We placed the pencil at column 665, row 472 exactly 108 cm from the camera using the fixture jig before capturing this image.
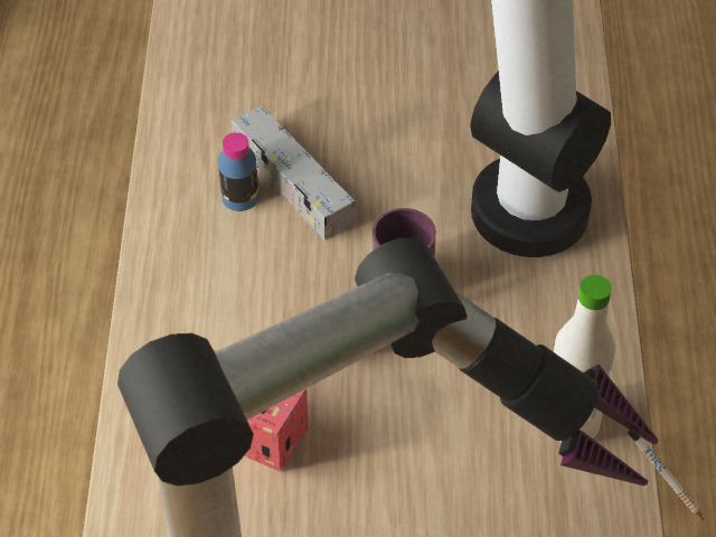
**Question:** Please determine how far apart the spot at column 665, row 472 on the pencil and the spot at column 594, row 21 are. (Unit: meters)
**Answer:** 0.65 m.

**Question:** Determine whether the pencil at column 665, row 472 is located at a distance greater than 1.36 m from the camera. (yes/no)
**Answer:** No.

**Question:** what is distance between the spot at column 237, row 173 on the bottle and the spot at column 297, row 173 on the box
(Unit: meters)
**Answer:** 0.06 m.

